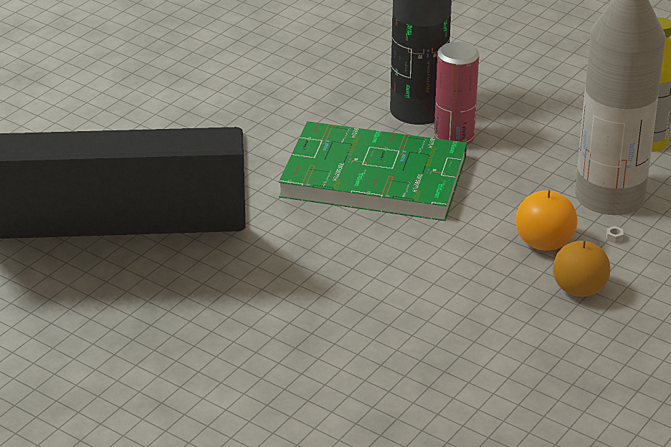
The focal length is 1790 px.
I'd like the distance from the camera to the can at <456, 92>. 7.5 ft
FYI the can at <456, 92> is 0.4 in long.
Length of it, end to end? It looks closer to 0.4 ft, so I'd double-check that 0.4 in.
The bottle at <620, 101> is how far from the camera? 7 ft
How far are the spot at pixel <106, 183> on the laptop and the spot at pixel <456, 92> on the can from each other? 1.6 ft
